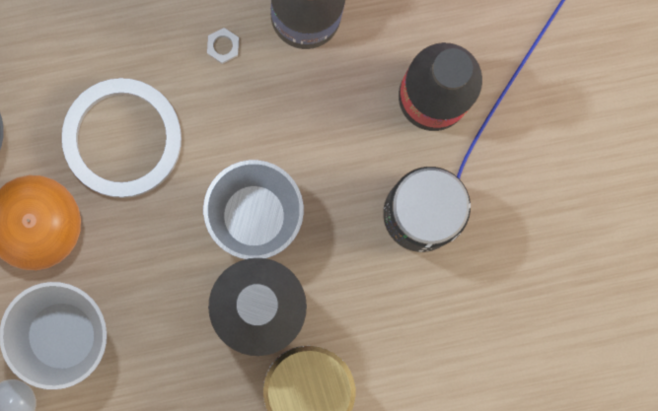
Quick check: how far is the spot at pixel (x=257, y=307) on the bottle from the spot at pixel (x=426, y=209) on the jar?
0.7 feet.
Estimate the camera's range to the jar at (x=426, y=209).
6.9 feet.
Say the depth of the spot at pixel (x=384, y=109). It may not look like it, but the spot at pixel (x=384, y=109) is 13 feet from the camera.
13 feet.
